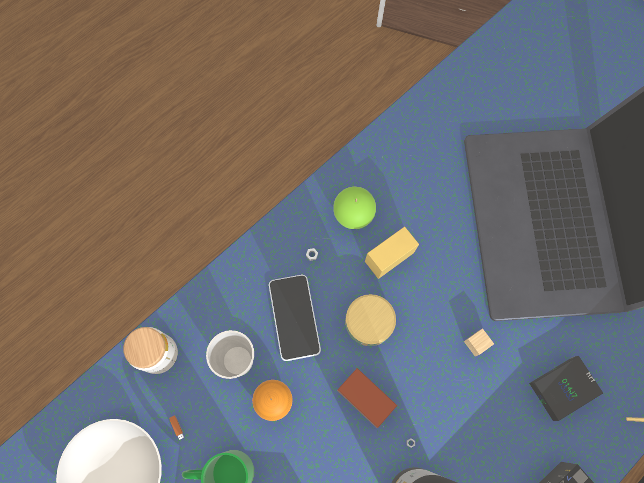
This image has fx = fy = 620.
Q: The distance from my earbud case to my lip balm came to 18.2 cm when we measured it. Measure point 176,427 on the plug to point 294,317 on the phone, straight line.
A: about 26.3 cm
